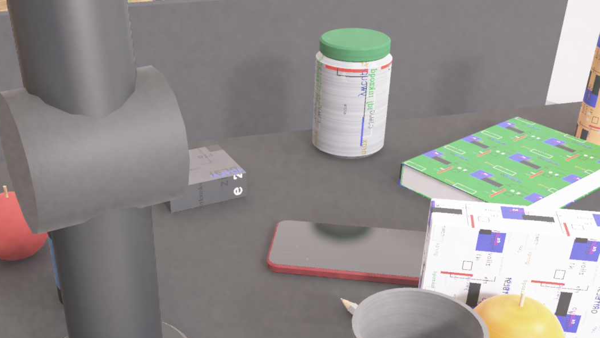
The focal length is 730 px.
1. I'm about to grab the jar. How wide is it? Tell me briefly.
The jar: about 0.077m.
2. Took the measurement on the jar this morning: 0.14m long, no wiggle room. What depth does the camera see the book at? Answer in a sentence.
It's 0.736m away.
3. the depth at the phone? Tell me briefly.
Depth: 0.64m.
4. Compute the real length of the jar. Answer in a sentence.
It's 0.14m.
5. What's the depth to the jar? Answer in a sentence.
The depth is 0.77m.
